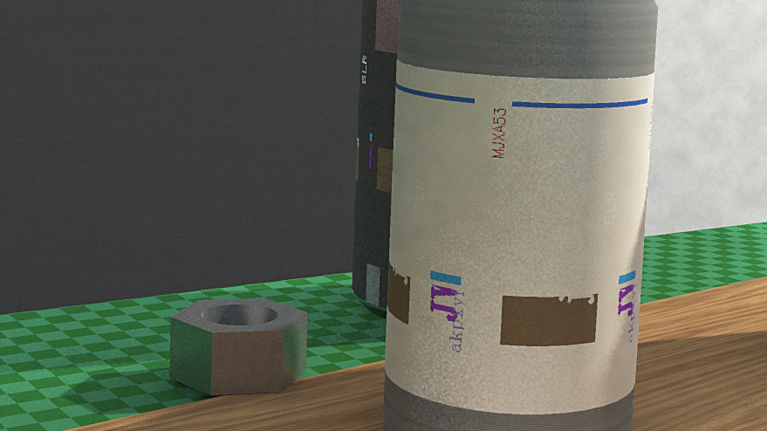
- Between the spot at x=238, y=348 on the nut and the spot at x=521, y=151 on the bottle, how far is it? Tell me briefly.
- About 0.104 m, straight-line.
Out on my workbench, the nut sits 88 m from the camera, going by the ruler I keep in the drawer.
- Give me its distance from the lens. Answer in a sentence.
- 88 m can't be right. It looks like about 0.367 m.
